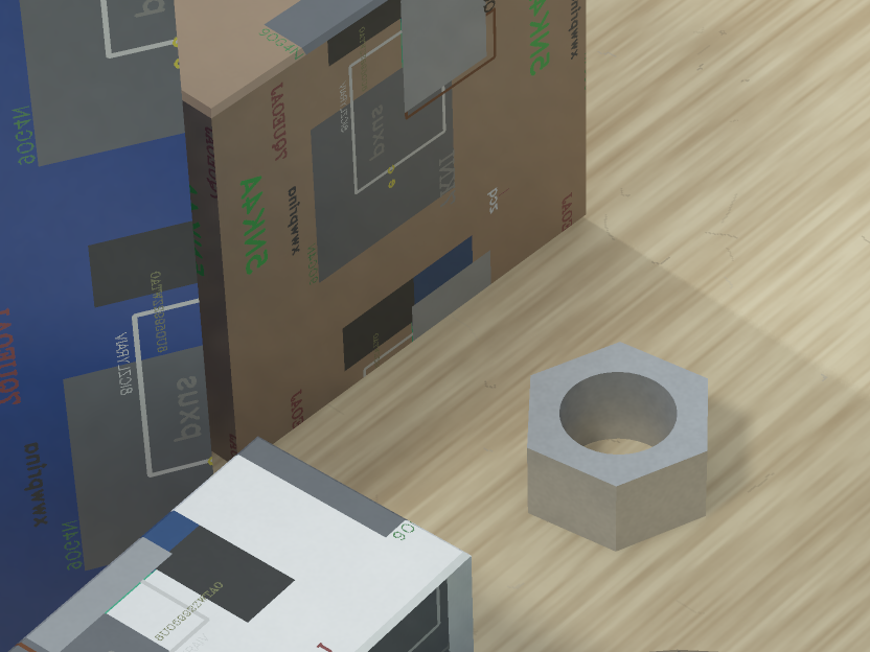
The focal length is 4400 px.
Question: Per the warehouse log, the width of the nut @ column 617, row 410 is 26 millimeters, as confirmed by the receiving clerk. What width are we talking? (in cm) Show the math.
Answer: Real span = 2.6 cm, as given
So the width is 2.6 cm.
